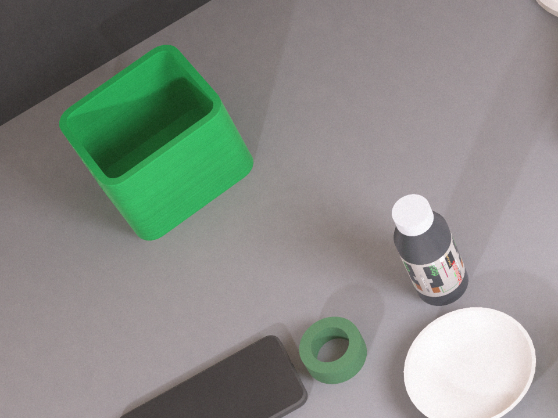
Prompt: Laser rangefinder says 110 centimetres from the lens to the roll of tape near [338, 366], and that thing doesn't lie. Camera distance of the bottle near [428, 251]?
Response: Approximately 107 centimetres

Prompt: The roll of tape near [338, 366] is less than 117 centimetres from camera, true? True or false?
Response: True

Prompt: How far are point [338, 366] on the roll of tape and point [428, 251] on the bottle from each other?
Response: Approximately 10 centimetres

